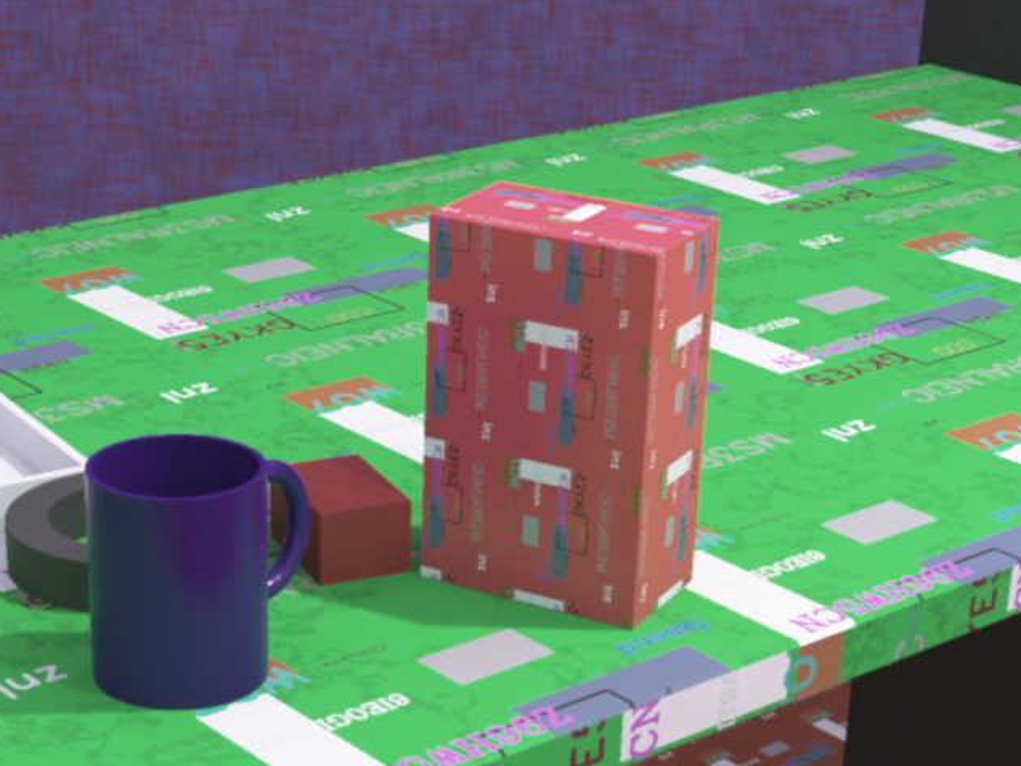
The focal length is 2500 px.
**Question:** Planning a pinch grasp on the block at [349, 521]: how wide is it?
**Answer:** 1.8 in

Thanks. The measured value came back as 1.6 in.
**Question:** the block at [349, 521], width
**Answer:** 1.6 in

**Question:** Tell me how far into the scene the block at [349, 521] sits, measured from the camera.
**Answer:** 38.4 in

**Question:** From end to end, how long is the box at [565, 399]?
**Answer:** 6.2 in

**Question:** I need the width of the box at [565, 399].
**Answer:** 4.2 in

